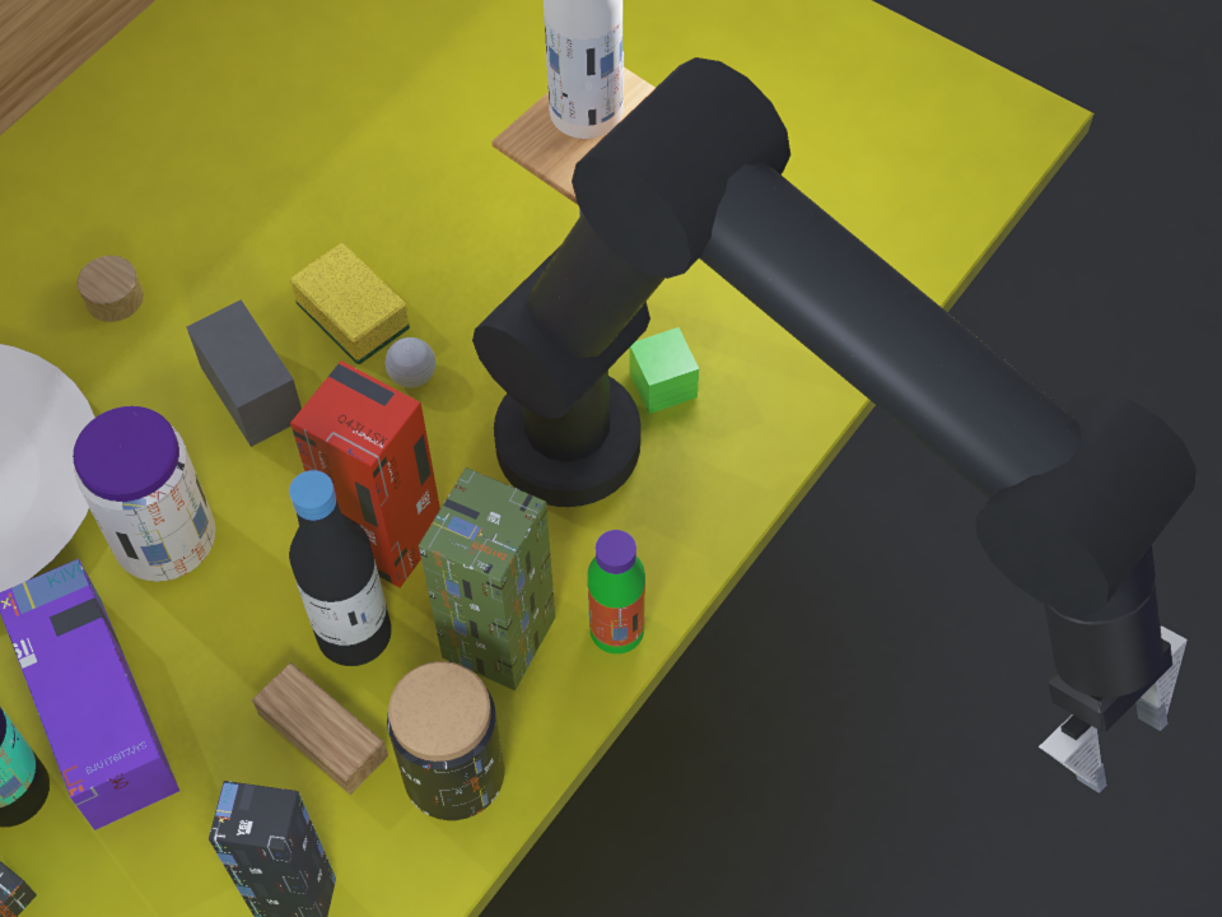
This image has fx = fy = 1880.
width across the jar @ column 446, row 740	0.07 metres.
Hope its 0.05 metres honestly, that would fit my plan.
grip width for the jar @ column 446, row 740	0.07 metres.
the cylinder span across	0.05 metres.
